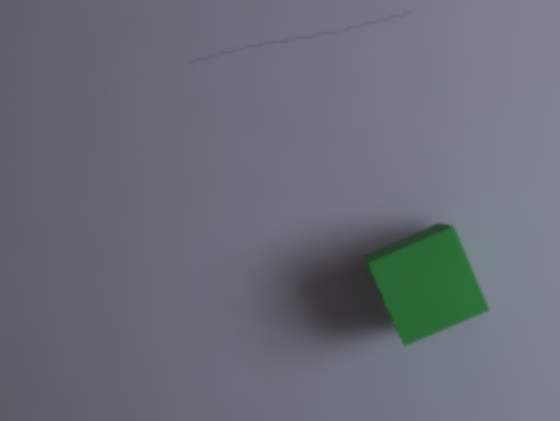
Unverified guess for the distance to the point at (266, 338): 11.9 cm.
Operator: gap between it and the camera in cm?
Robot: Measured from the camera, the point at (266, 338) is 23.5 centimetres away.
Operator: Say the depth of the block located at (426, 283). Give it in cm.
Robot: Measured from the camera, the block located at (426, 283) is 20.4 centimetres away.
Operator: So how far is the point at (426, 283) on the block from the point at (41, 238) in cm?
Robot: Between the point at (426, 283) on the block and the point at (41, 238), the distance is 13.1 centimetres.
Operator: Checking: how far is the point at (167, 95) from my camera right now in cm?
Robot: The point at (167, 95) has a depth from the camera of 23.6 centimetres.
